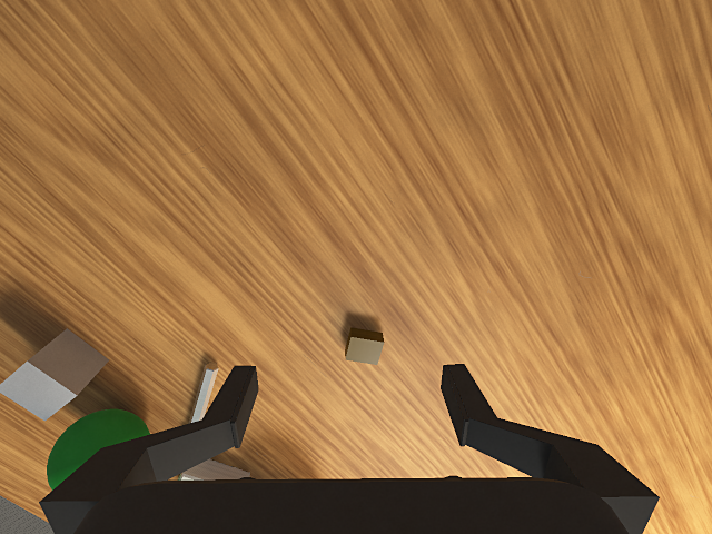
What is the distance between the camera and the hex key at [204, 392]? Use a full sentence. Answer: The scene depth at the hex key at [204, 392] is 24.3 cm.
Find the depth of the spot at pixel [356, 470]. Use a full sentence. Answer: The spot at pixel [356, 470] has a depth from the camera of 29.1 cm.
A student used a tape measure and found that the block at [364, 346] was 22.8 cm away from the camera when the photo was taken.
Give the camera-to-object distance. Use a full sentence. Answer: The z-distance from the camera to the block at [364, 346] is 22.8 cm.
